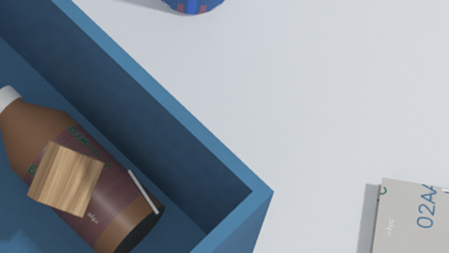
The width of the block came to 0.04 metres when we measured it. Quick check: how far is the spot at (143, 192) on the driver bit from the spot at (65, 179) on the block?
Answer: approx. 0.06 metres
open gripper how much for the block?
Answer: 0.04 metres
